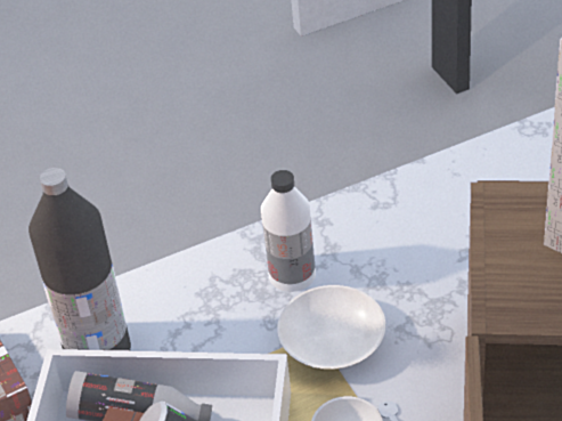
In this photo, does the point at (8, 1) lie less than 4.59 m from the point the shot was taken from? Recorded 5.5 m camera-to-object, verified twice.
no
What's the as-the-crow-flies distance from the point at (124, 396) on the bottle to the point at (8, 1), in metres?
roughly 3.51 m
